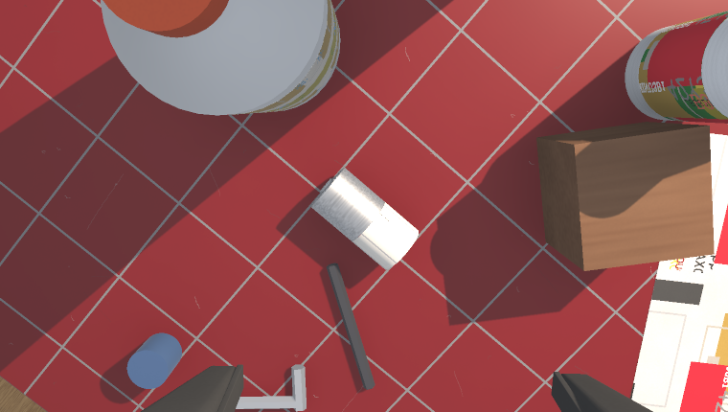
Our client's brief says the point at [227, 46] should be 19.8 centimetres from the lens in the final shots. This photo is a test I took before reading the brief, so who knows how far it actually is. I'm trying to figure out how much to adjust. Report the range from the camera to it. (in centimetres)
approx. 15.9 centimeters
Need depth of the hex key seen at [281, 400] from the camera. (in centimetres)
approx. 31.9 centimeters
